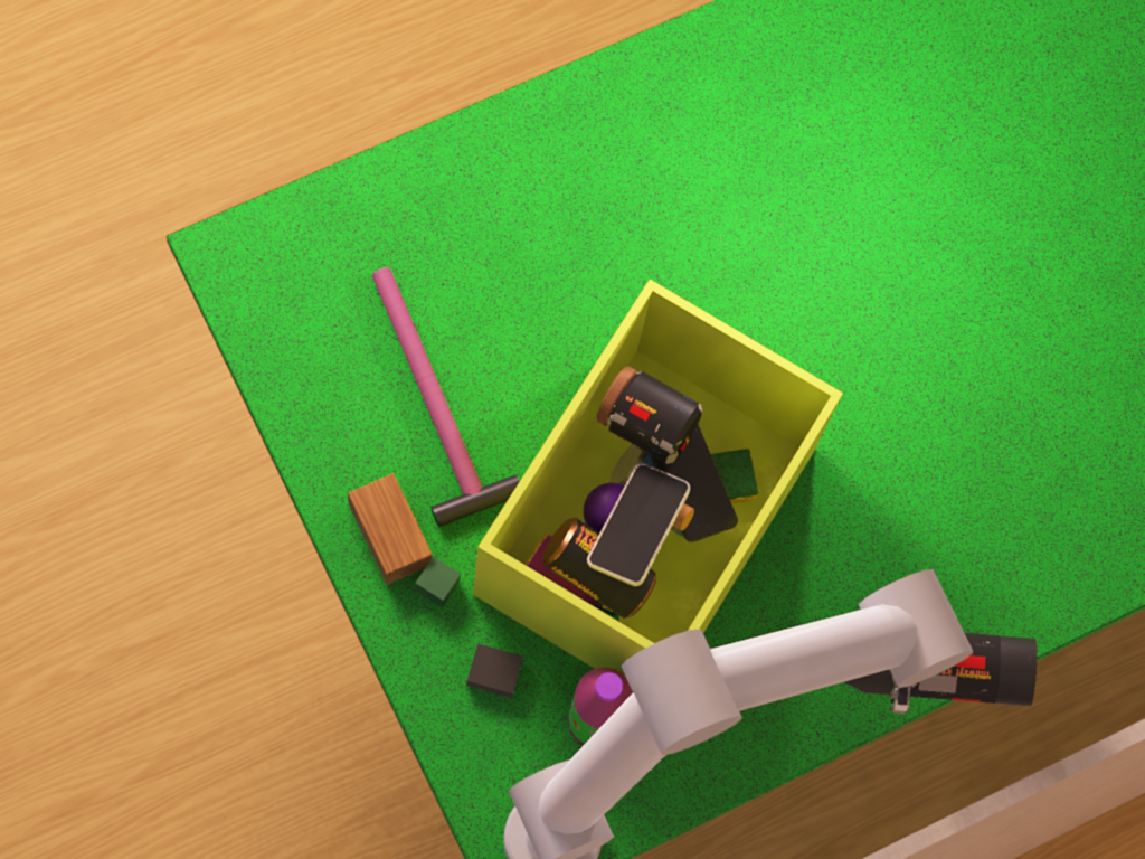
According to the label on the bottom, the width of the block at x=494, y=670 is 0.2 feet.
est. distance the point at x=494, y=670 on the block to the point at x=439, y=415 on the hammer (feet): 1.2
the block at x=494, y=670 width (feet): 0.2
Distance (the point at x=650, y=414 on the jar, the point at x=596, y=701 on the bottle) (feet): 1.2
